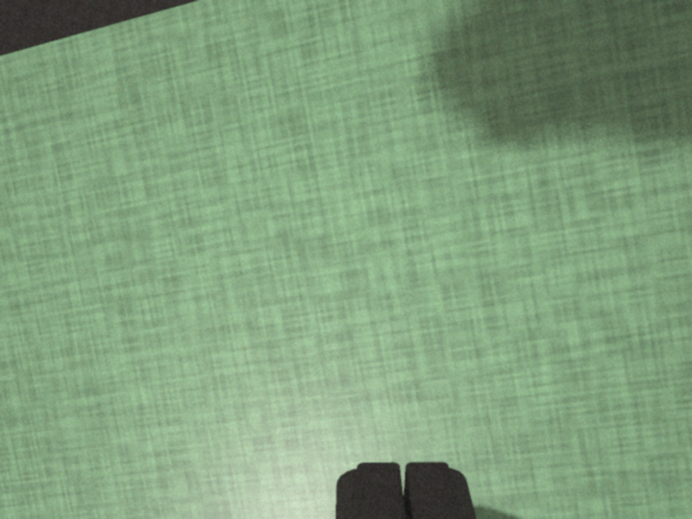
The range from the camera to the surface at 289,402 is 233 mm.
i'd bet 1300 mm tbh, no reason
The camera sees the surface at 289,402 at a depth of 233 mm.
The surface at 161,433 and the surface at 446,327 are 145 mm apart.
